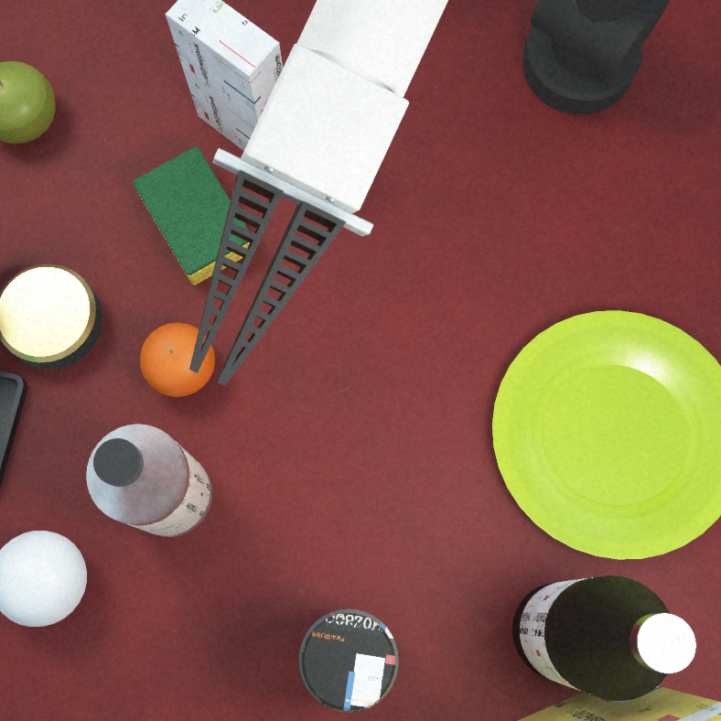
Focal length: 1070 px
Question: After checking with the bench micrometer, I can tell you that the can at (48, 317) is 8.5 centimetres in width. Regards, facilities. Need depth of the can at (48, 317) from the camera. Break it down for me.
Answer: Real size = 8.5 cm (as stated)
Edges: (10, 279), (86, 354)
Apparent size = sqrt((86 - 10)^2 + (354 - 279)^2) = 107 px
Depth = focal length * real size / apparent size = 1070 * 8.5 / 107 = 85.0 cm
